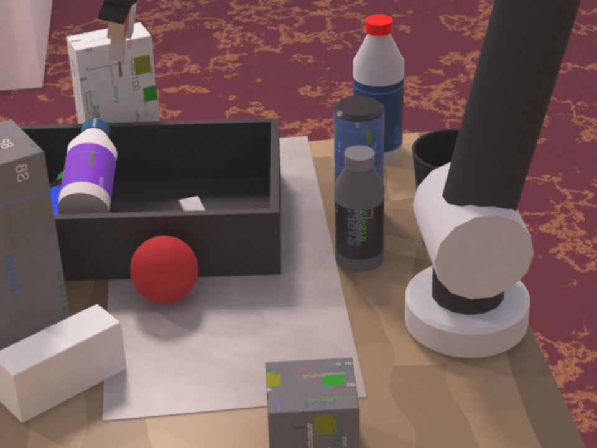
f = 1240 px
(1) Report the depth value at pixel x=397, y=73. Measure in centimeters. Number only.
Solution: 140
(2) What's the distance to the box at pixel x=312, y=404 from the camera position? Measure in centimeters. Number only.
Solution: 100
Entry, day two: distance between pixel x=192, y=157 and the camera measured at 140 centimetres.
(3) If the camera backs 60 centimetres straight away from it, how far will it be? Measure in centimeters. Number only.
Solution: 200
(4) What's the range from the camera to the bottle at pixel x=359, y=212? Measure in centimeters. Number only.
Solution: 122
